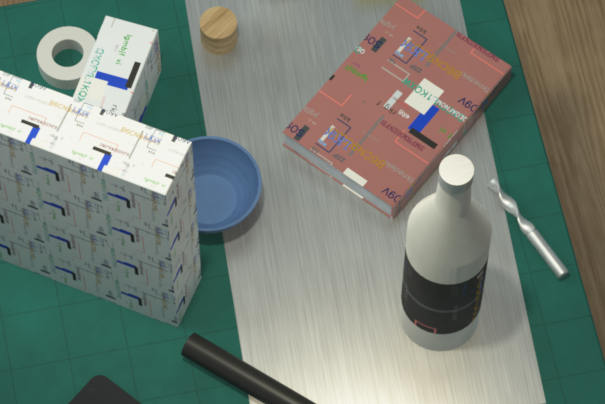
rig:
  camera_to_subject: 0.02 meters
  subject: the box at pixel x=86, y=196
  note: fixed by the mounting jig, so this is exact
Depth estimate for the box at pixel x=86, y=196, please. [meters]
About 2.38 meters, going by the photo. Is 0.02 meters a typo?

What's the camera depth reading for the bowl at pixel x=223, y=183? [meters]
2.63 meters

